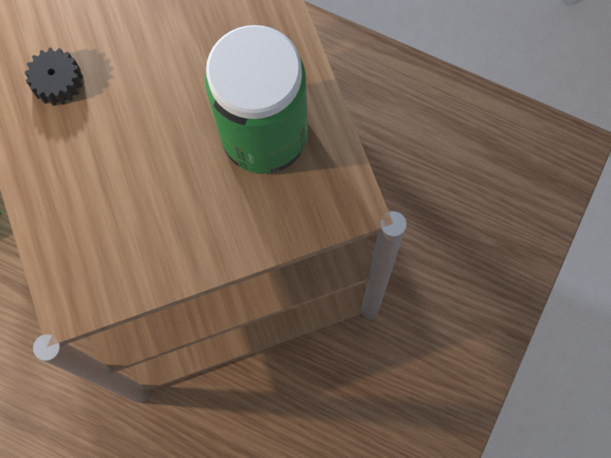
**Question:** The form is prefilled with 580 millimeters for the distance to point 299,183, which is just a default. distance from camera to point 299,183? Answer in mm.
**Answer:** 791 millimeters

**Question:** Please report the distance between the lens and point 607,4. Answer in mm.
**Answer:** 2198 millimeters

